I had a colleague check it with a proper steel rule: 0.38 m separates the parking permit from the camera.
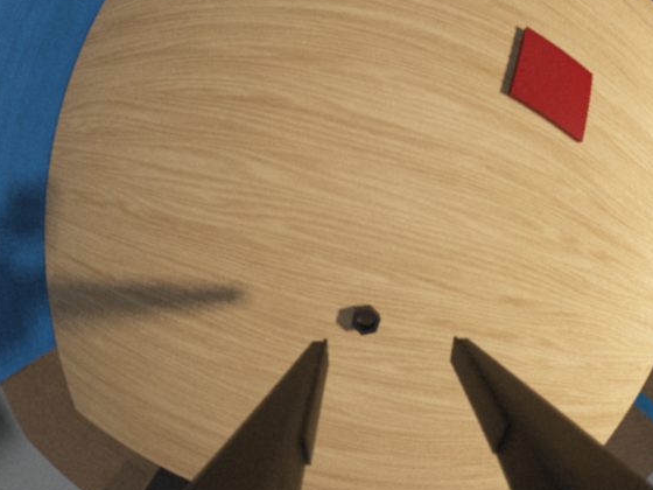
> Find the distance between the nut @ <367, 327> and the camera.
0.171 m
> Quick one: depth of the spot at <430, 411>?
0.18 m
